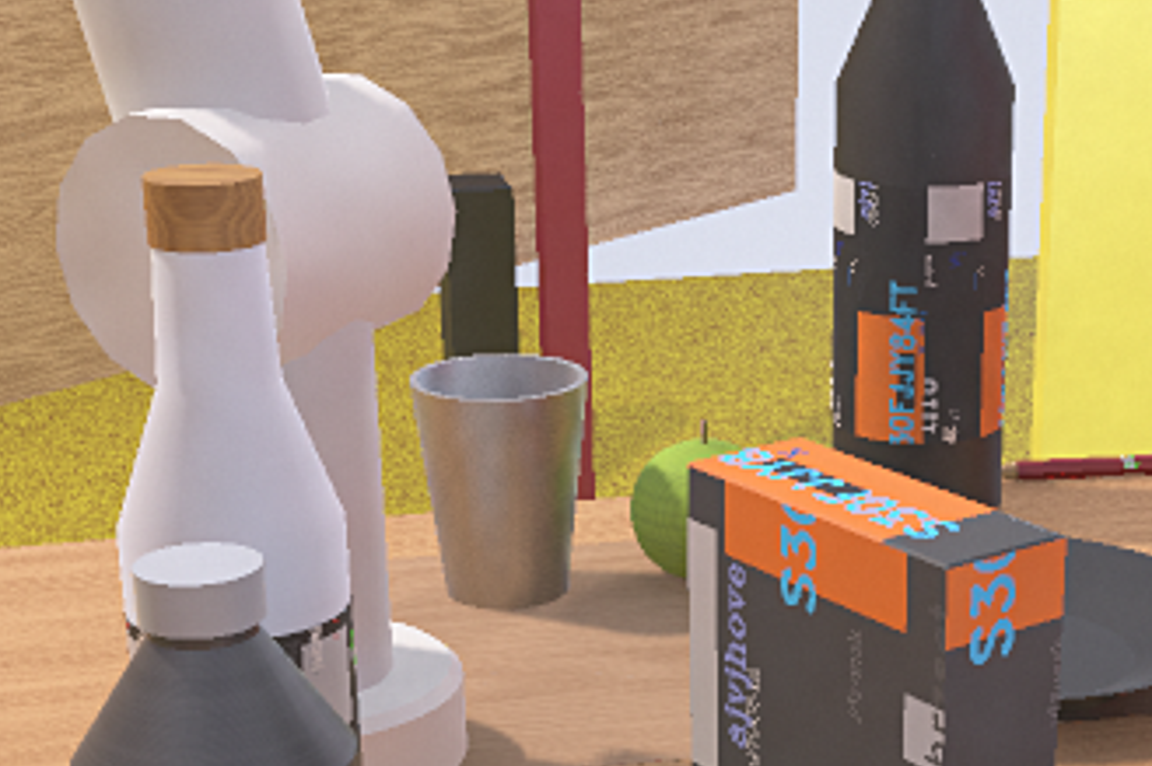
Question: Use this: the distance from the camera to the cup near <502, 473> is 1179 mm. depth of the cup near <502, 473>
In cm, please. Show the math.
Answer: Depth: about 117.9 cm (given)
Answer: 117.9 cm
